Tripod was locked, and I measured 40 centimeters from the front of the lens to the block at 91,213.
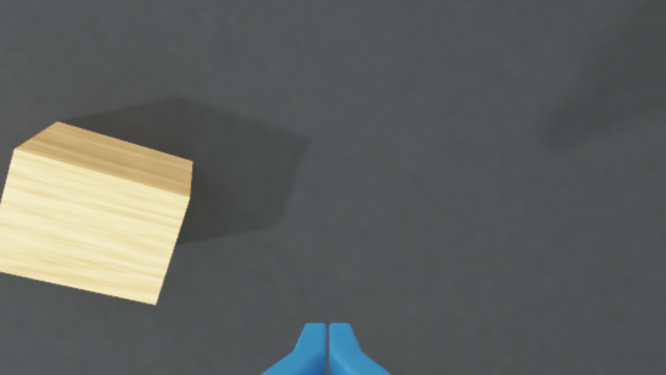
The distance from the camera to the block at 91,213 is 40 centimeters.
